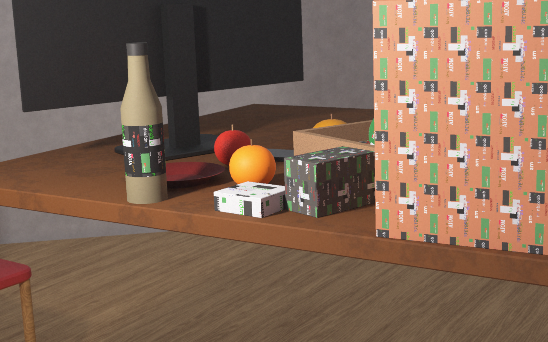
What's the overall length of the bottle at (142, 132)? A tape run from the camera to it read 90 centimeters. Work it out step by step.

Depth = 90.0 cm (as stated)
Edge pixels: (136, 42), (148, 203)
Apparent size = √((148 - 136)² + (203 - 42)²) = 161 px
Focal length ≈ 870 px
Actual size = depth × apparent size / focal length = 90.0 × 161 / 870 = 16.7 cm
